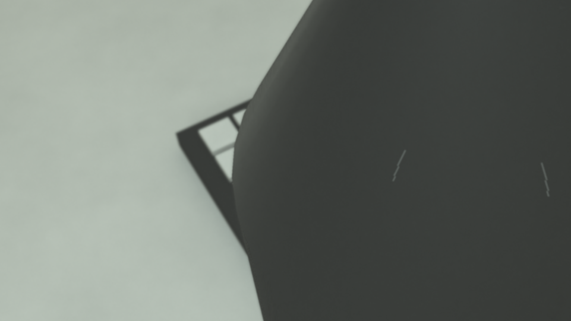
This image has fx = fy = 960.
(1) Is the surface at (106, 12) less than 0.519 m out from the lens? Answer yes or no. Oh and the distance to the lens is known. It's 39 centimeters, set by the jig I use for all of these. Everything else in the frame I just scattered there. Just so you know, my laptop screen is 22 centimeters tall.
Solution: Yes.
